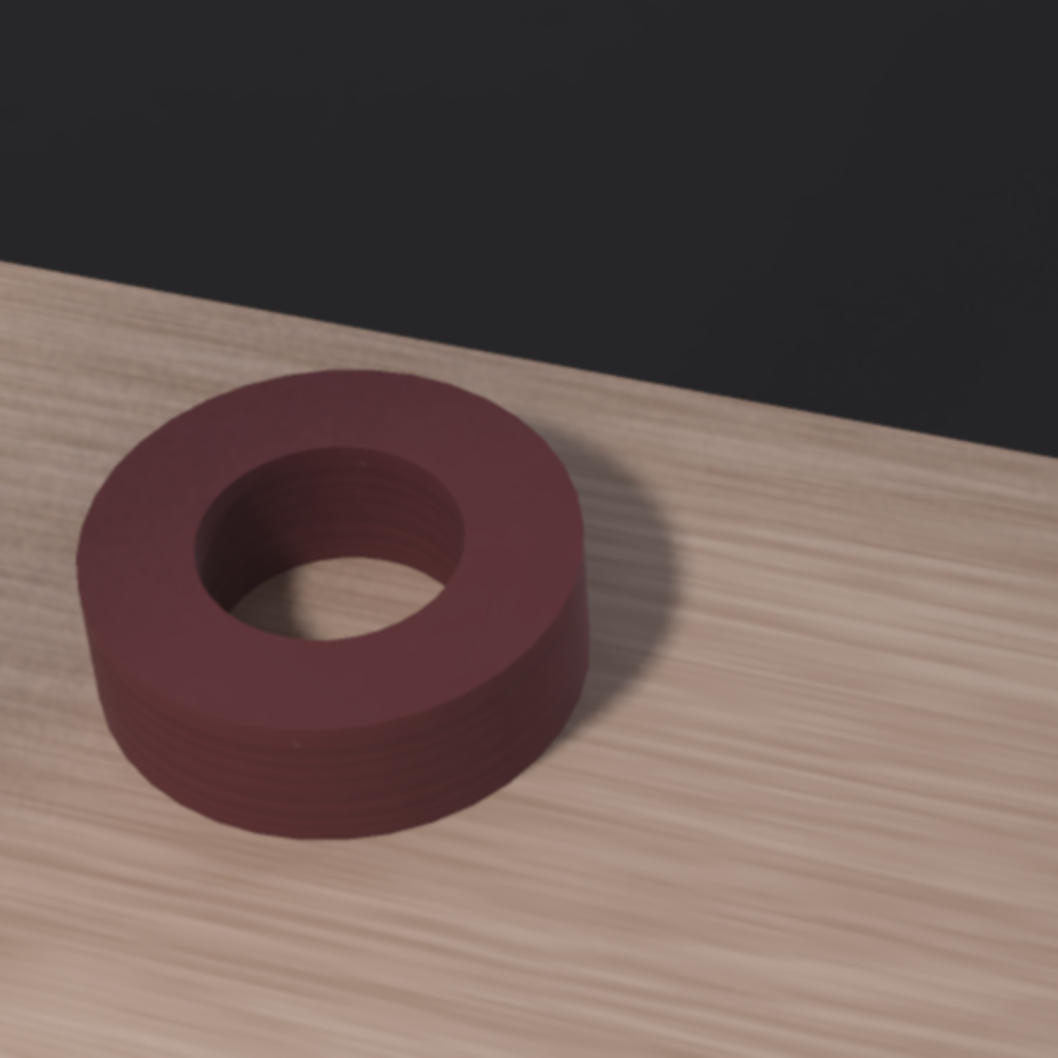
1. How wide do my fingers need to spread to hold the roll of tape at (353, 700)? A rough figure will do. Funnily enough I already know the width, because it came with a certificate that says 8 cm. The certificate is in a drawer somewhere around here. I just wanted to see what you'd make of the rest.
8 cm, going by the figure you gave.
